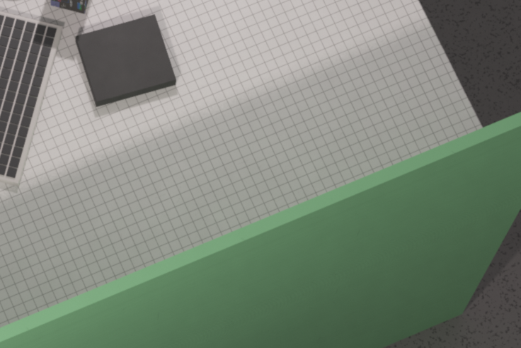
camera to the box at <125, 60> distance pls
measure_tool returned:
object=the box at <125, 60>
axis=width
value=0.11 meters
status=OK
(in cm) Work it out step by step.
Actual span ≈ 11.0 cm (from the question)
Endpoints: (85, 71), (165, 49)
Span in the image = √((165 - 85)² + (71 - 49)²) = 83 px
Focal length ≈ 2670 px
Depth = focal length · actual span / span in the image = 2670 · 11.0 / 83 = 353.9 cm
